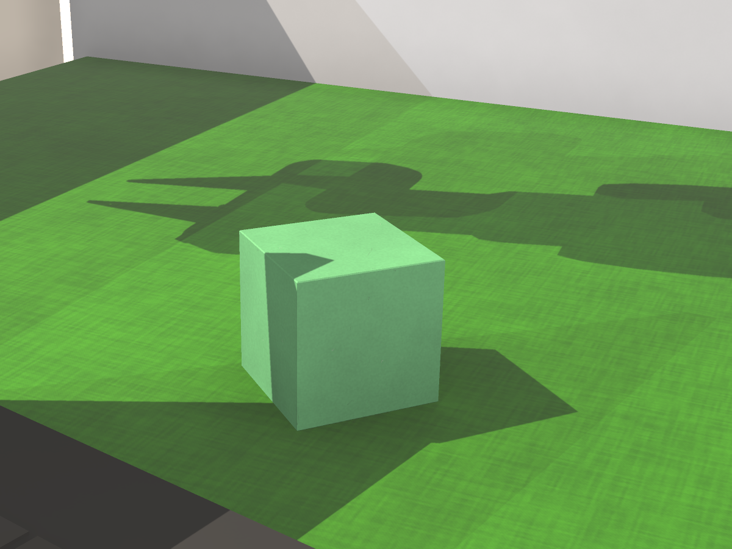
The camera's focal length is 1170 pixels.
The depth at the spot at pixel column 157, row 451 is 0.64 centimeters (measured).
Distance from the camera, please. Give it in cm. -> 0.64 centimeters can't be right. It looks like about 32.8 centimeters.
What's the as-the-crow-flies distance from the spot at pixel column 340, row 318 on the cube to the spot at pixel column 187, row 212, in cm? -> Approx. 20.6 centimeters.
